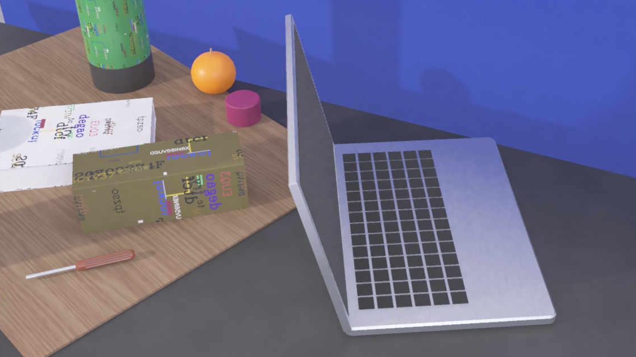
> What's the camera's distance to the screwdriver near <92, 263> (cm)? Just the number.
91
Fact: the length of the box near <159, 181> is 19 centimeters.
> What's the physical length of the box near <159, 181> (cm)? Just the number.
19
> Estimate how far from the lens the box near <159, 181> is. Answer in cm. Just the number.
96
